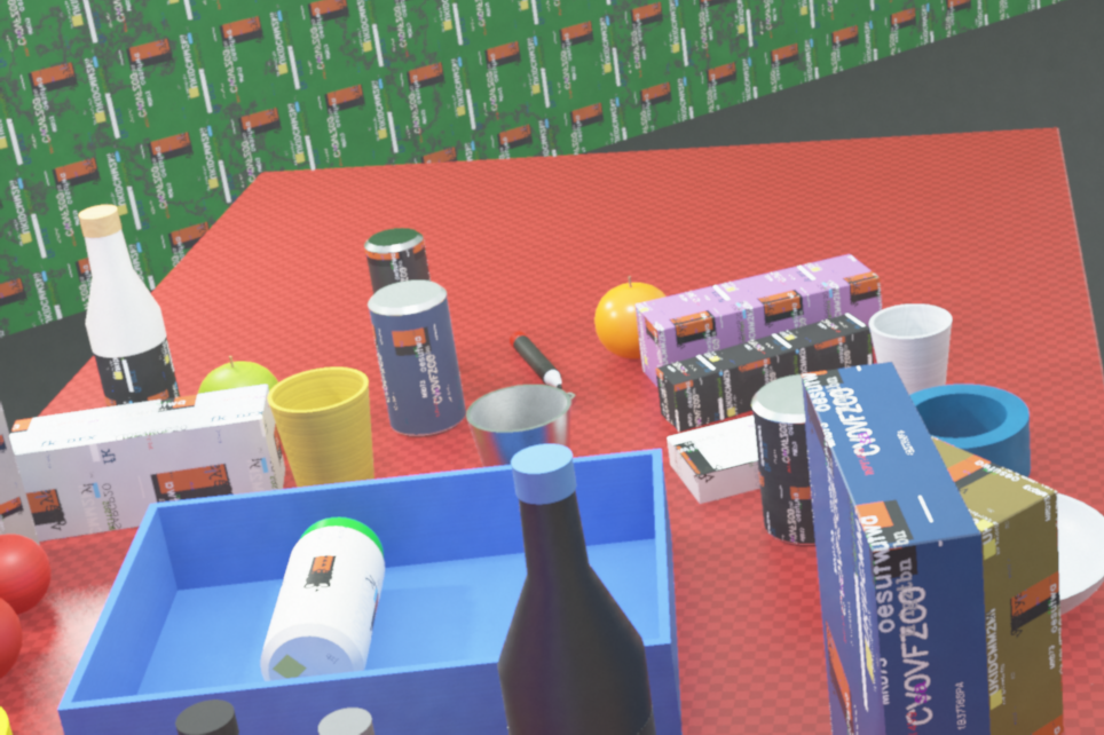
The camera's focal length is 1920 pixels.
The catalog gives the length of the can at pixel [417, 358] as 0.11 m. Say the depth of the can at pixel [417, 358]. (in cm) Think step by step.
Real size = 11.0 cm, as given
Edge pixels: (404, 281), (432, 435)
Size in pixels = √((432 - 404)² + (435 - 281)²) = 157 px
Depth = focal length · real size / size in pixels = 1920 · 11.0 / 157 = 134.5 cm
